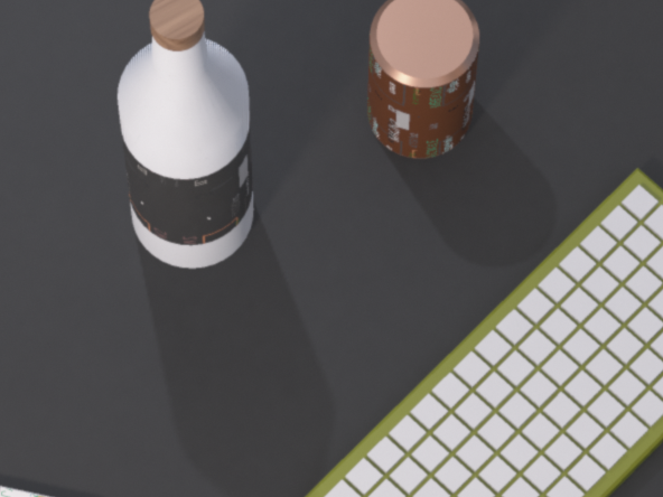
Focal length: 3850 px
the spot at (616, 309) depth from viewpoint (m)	2.4
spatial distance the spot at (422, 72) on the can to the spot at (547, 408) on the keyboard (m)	0.2
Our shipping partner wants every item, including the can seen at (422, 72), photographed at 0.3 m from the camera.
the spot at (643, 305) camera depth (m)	2.4
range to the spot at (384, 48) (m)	2.3
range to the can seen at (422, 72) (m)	2.3
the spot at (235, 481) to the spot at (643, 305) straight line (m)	0.3
